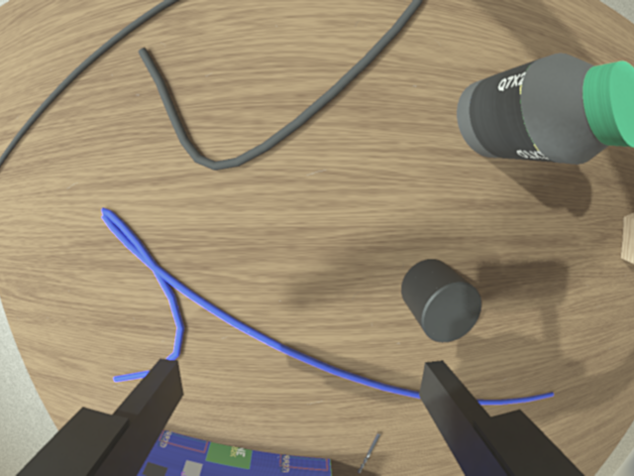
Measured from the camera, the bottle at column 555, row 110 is 8.6 centimetres away.
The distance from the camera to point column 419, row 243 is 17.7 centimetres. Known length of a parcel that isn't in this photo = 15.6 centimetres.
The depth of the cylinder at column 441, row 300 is 14.4 centimetres.
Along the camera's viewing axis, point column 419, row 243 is 17.7 centimetres out.
